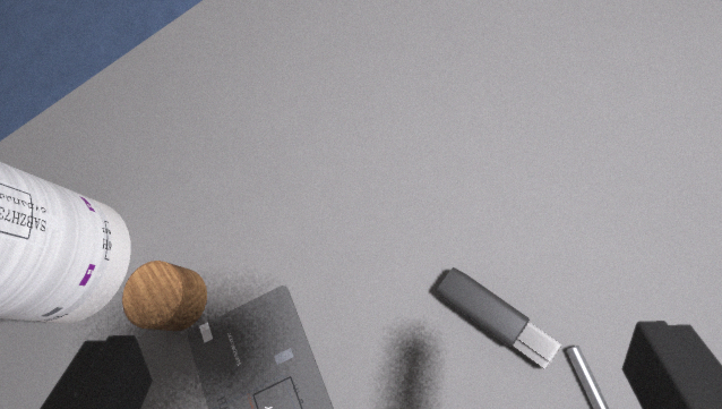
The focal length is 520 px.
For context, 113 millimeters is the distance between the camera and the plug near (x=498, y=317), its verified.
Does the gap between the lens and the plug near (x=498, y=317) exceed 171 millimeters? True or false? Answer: false
